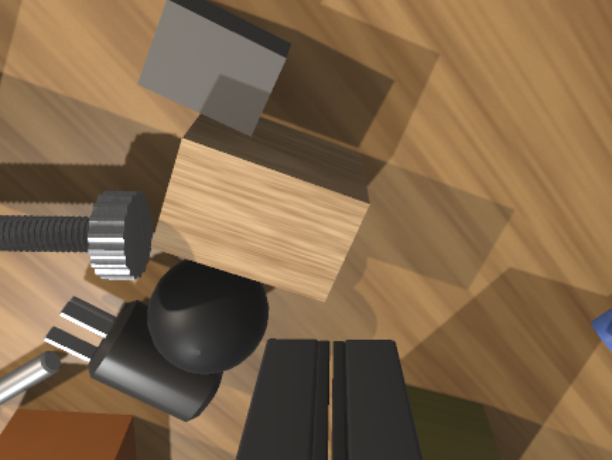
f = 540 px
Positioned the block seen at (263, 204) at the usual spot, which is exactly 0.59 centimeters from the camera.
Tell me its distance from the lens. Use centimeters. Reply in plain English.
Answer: That 0.59 centimeters doesn't fit this picture. I'd estimate 14.7 centimeters.
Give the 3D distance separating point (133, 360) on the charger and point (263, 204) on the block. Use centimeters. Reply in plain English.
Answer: Close to 8 centimeters.
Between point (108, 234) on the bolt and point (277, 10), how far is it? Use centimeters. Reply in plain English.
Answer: Just about 8.4 centimeters.
